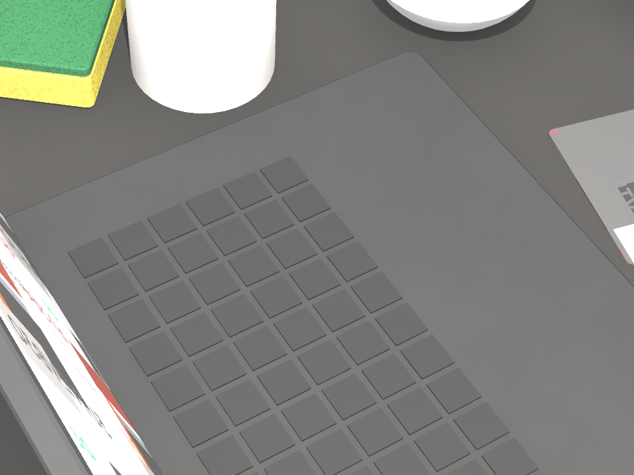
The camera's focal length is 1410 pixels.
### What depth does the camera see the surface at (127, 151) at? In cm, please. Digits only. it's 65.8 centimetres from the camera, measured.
65.8

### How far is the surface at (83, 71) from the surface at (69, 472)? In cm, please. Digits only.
35.9

